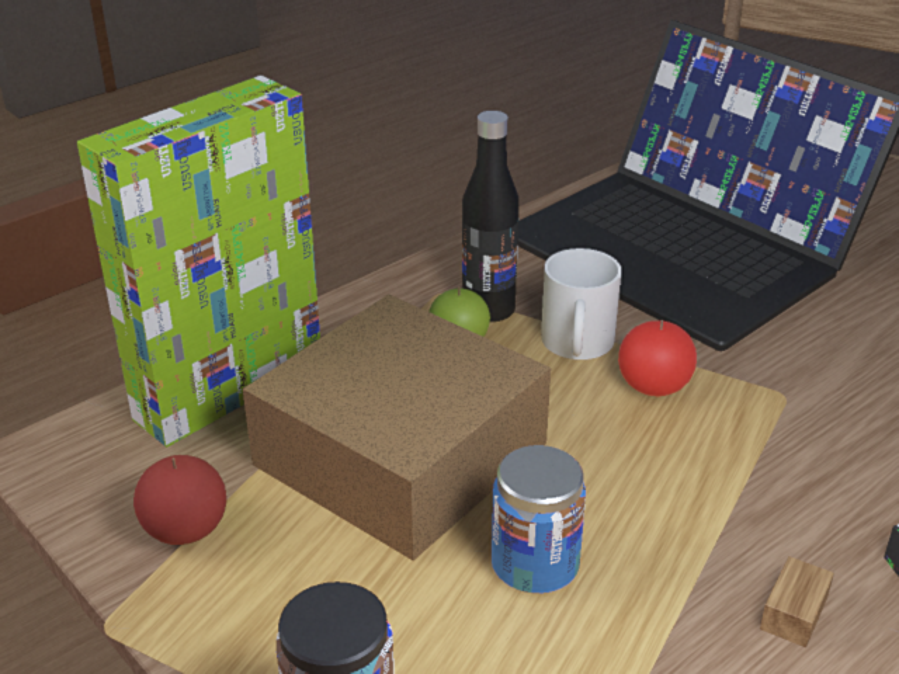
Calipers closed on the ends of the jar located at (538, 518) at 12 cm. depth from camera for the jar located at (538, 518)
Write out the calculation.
Actual size = 12.0 cm (as stated)
Endpoints: (536, 592), (541, 446)
Size in pixels = √((541 − 536)² + (592 − 446)²) = 146 px
Focal length ≈ 1190 px
Depth = focal length × actual size / size in pixels = 1190 × 12.0 / 146 = 97.8 cm
